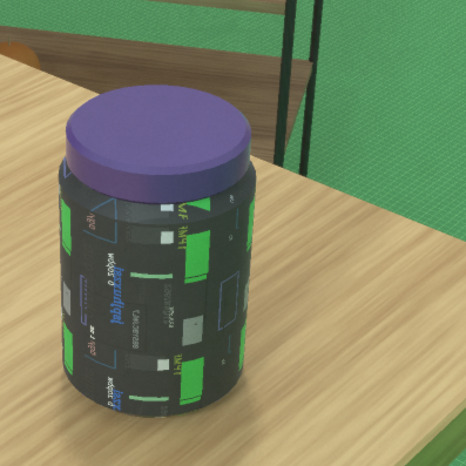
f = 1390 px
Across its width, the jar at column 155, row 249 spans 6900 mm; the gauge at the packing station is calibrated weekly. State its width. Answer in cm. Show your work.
6900 mm can't be right, so I'll go by the picture.
Depth: about 51.1 cm
Opposite edges: (60, 251), (250, 251)
Apparent span = 250 - 60 = 190 px
Physical span = depth * apparent span / focal length = 51.1 * 190 / 1390 = 7.0 cm
